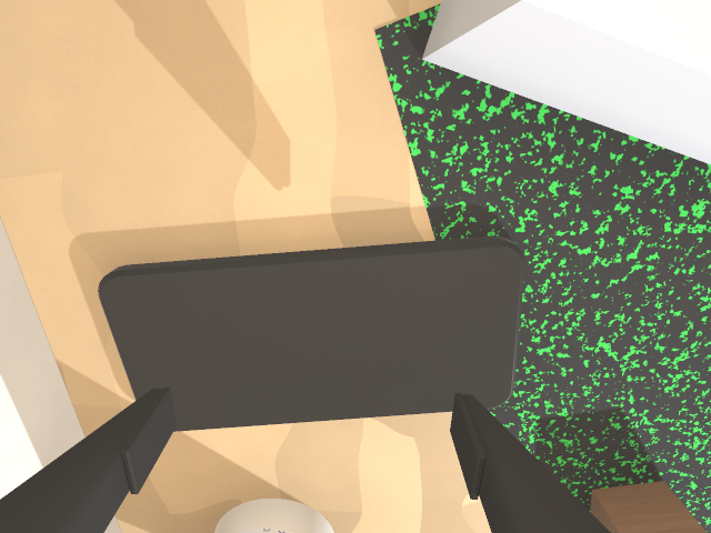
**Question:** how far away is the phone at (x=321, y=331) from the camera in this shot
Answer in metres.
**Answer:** That's 0.149 meters.

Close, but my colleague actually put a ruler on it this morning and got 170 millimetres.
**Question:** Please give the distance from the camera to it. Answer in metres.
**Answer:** That's 0.17 meters.

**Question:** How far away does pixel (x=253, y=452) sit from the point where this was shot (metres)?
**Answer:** The depth is 0.208 meters.

